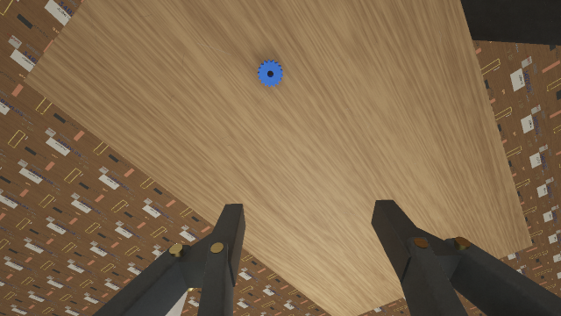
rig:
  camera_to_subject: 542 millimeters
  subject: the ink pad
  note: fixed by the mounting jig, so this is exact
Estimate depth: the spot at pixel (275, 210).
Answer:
Roughly 433 millimeters from the viewpoint.
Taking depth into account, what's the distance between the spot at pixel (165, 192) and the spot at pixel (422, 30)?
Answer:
Estimated: 1588 millimeters.
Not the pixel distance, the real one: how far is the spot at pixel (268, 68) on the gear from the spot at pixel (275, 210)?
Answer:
That's roughly 255 millimeters.
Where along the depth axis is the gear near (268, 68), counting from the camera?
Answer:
Estimated at 295 millimeters.
